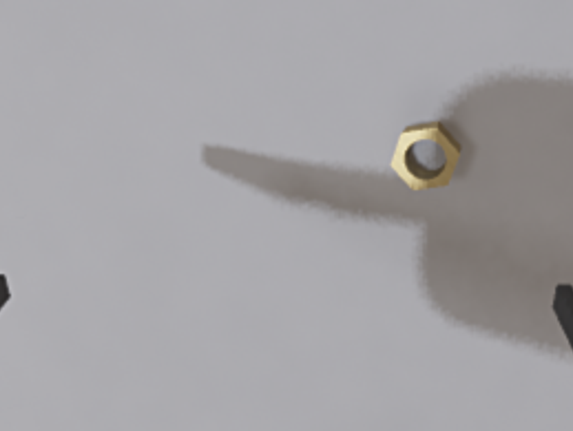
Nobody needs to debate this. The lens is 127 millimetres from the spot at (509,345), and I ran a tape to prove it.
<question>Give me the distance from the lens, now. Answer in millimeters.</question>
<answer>127</answer>
